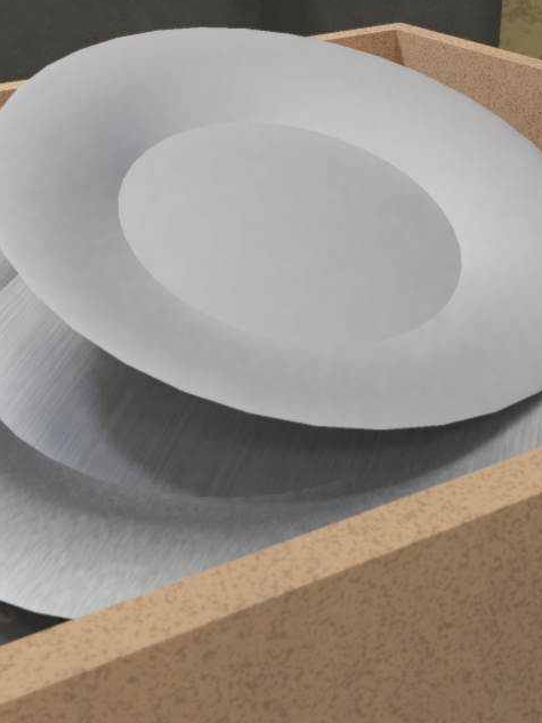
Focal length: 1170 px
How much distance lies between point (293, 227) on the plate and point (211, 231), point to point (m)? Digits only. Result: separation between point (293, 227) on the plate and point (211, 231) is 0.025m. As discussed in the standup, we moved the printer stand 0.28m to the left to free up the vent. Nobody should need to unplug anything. 0.025
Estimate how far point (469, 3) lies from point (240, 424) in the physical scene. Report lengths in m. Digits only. 2.676
